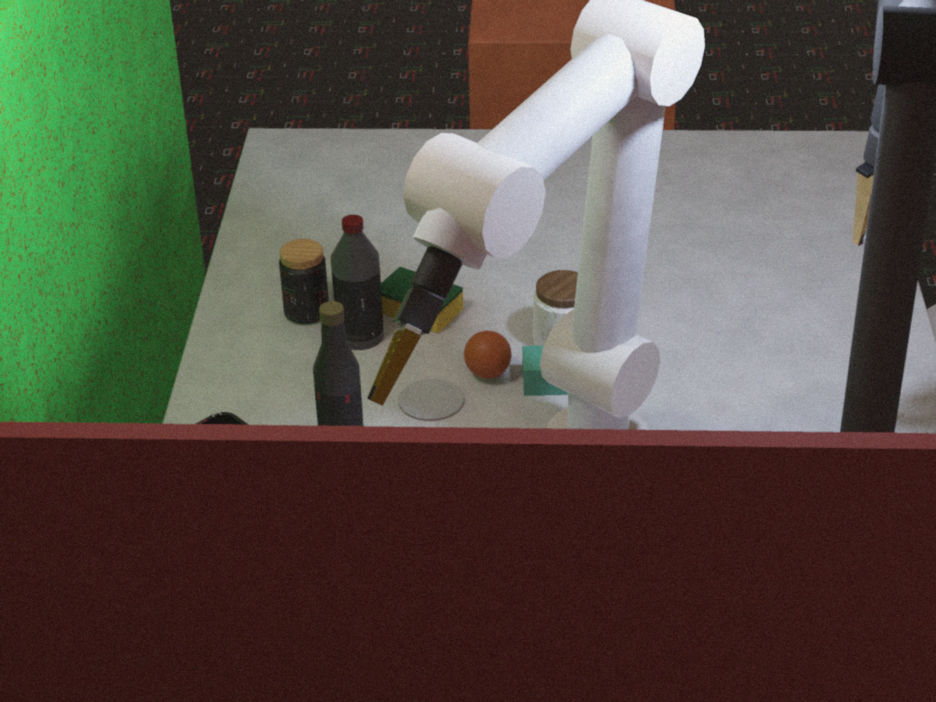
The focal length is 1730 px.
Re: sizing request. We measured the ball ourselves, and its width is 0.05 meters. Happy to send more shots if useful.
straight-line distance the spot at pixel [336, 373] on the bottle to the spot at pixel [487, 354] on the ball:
0.21 meters.
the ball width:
0.05 meters.
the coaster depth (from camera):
1.84 meters.
